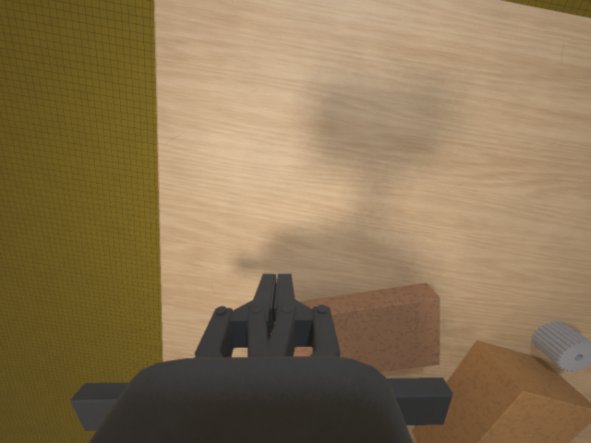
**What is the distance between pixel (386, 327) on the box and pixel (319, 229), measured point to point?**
about 9.4 cm

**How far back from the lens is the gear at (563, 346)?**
about 19 cm

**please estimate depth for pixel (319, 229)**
about 18.4 cm

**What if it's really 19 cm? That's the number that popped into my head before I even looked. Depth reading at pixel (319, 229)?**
about 18.4 cm

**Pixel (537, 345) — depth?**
about 20.9 cm

